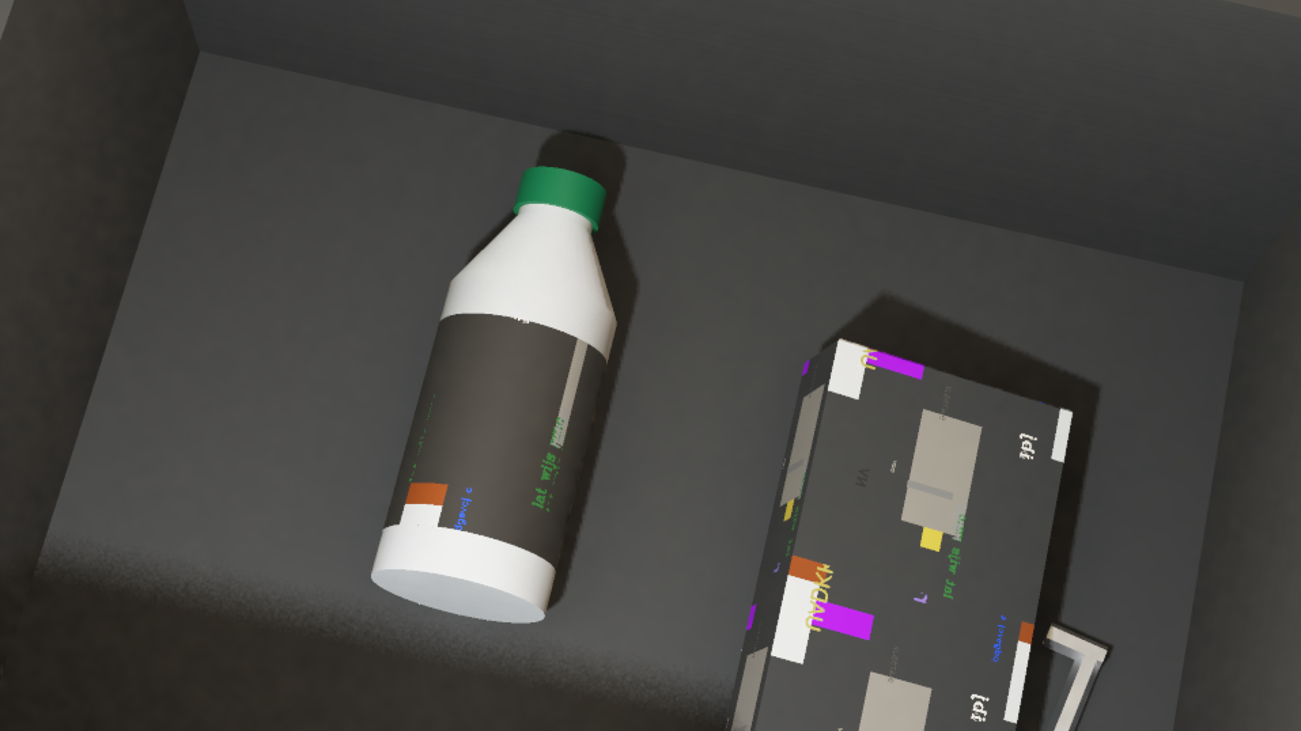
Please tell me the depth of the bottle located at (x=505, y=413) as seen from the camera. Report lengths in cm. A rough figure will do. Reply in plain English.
It's roughly 90 cm from the lens.

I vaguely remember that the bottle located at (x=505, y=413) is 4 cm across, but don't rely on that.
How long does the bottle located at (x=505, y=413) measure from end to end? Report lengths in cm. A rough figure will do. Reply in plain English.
It measures roughly 15 cm.

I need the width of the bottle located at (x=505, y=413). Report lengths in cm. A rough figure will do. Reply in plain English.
Something like 6 cm.

